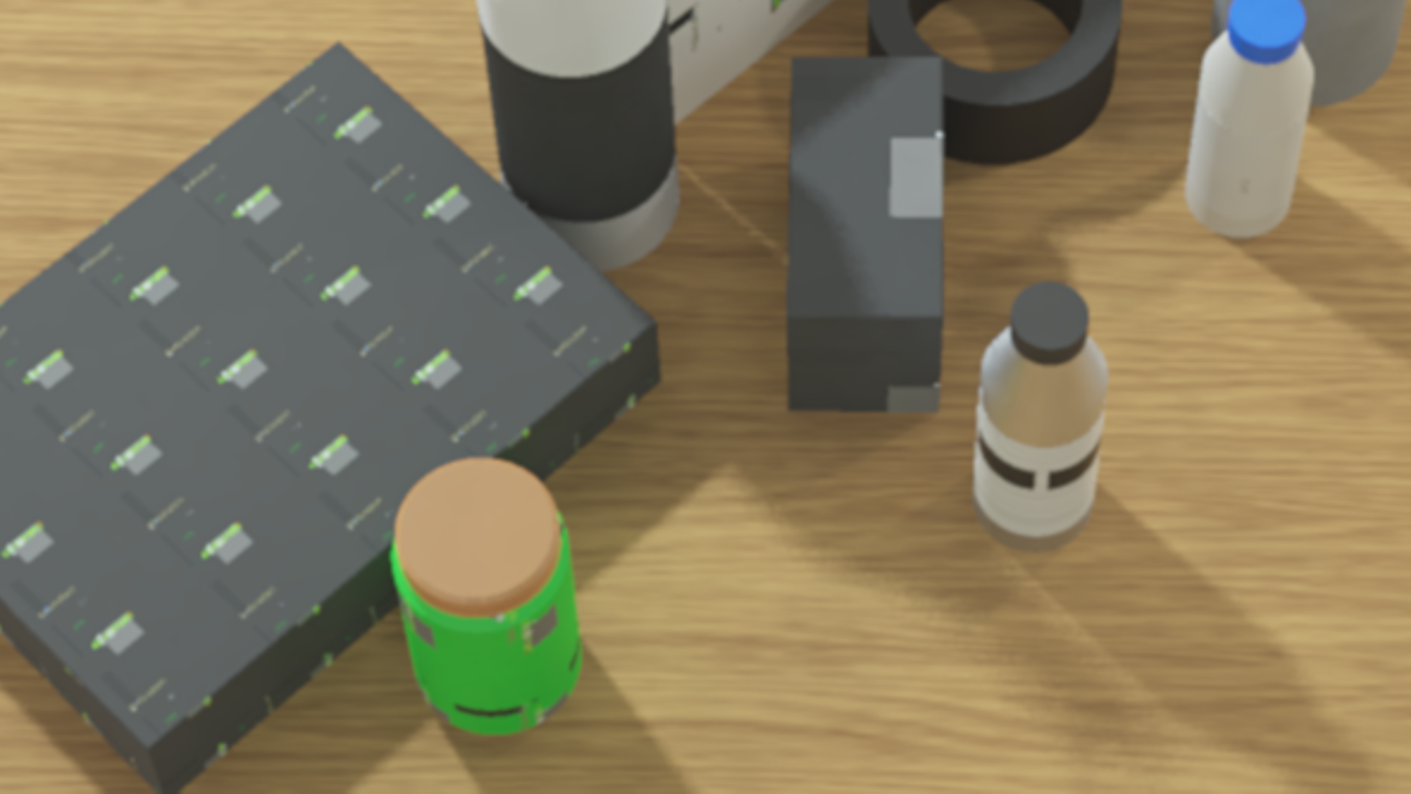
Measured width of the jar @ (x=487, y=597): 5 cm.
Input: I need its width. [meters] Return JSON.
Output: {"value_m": 0.05}
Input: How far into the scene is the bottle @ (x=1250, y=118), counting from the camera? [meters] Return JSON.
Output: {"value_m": 1.22}
